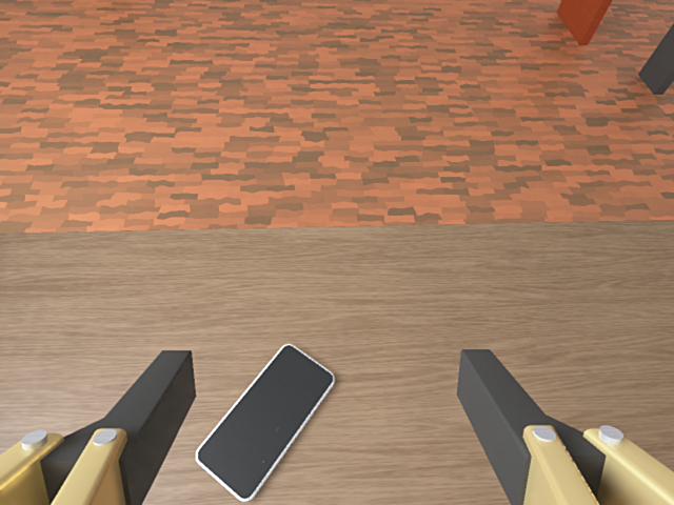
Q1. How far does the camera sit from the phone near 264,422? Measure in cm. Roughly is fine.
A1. 46 cm.

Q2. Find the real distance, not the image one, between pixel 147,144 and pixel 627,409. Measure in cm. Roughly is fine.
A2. 178 cm.

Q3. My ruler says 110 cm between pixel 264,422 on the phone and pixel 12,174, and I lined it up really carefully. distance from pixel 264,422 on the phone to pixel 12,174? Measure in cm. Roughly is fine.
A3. 110 cm.

